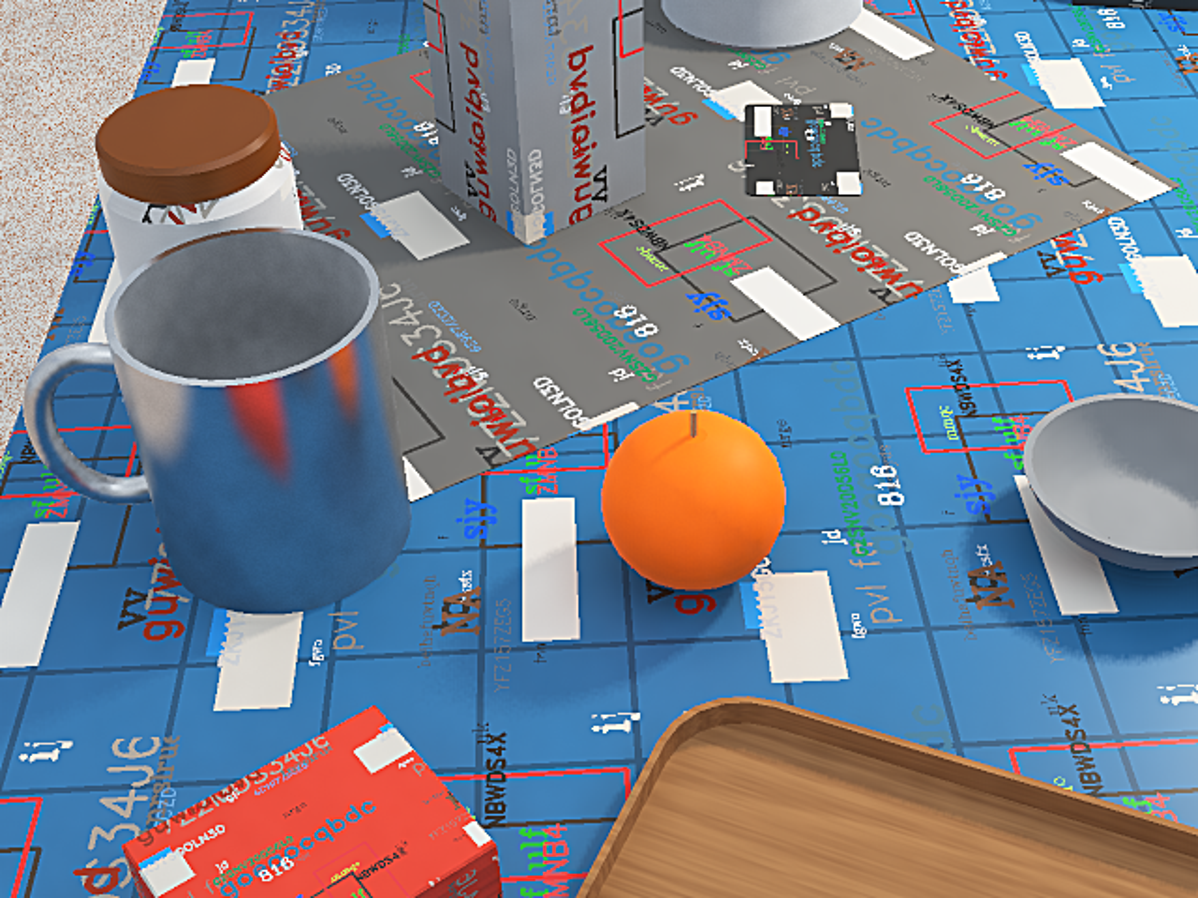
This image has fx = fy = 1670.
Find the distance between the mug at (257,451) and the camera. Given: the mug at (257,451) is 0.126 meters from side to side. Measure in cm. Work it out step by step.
Real size = 12.6 cm, as given
Opposite edges: (38, 453), (394, 403)
Apparent size = √((394 − 38)² + (453 − 403)²) = 359 px
Depth = focal length × real size ÷ apparent size = 1670 × 12.6 ÷ 359 = 58.6 cm
